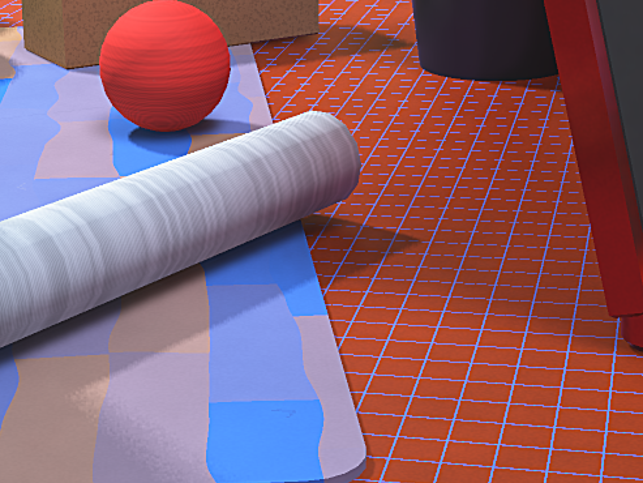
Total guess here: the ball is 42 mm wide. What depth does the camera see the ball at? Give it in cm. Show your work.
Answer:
True span ~ 3.9 cm
Endpoints: (99, 65), (230, 65)
Span in the image = 230 - 99 = 131 px
Focal length ~ 1750 px
Distance = focal length * true span / span in the image = 1750 * 3.9 / 131 = 52.1 cm
